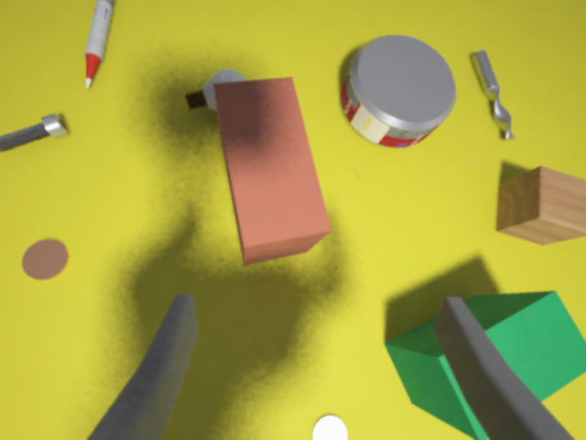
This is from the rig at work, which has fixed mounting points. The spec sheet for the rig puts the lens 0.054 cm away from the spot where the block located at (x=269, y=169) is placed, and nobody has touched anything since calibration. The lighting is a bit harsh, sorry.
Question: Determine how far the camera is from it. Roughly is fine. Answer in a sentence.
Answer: That 0.054 cm doesn't fit this picture. I'd estimate 17 cm.

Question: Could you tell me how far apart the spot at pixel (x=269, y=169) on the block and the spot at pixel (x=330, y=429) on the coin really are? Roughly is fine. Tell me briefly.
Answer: About 16 cm.

